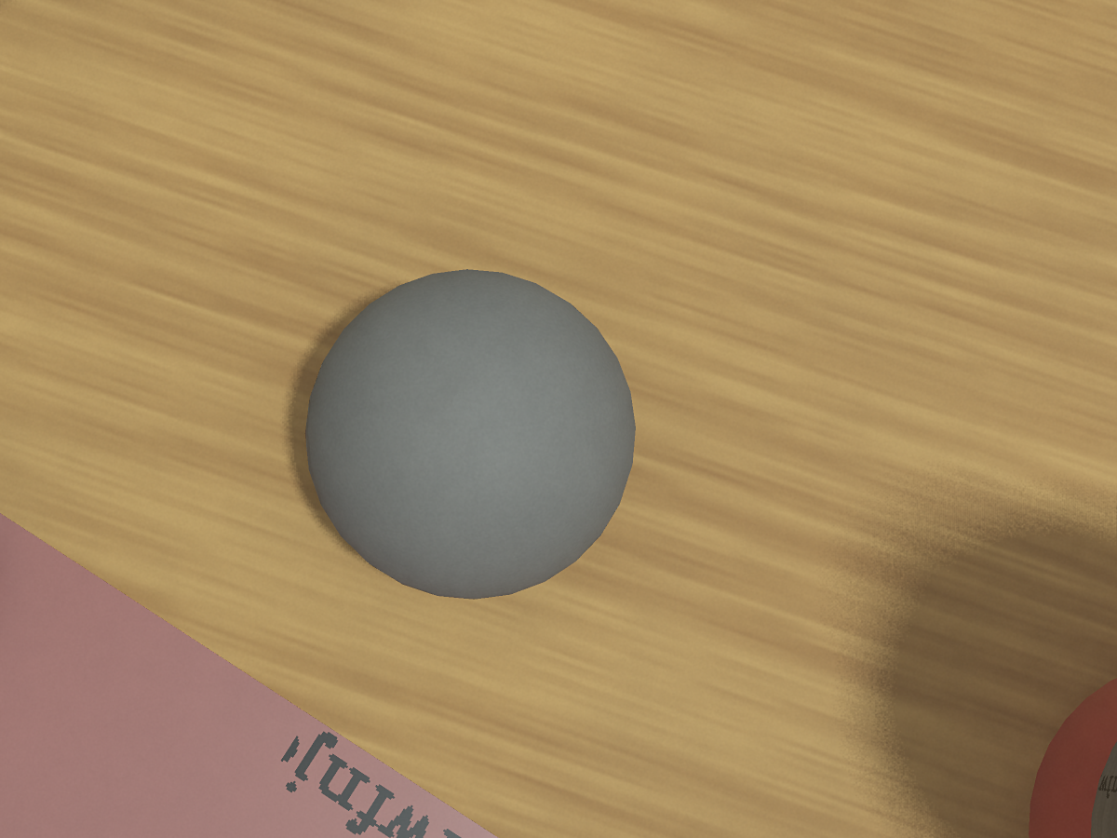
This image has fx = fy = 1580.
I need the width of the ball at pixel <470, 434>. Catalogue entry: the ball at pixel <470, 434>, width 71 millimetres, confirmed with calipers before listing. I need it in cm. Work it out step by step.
Physical size ≈ 7.1 cm (given)
So the width is 7.1 cm.
